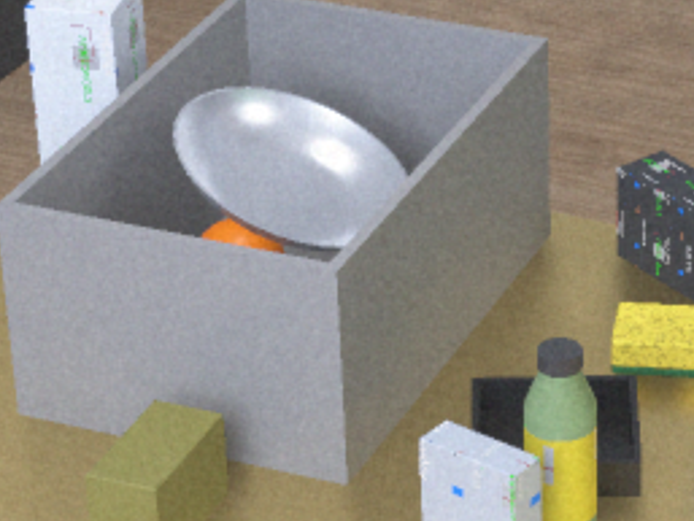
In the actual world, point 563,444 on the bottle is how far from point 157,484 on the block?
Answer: roughly 0.27 m
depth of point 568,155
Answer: roughly 4.18 m
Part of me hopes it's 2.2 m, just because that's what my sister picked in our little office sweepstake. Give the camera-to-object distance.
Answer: roughly 4.18 m
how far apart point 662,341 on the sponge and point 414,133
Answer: roughly 0.31 m
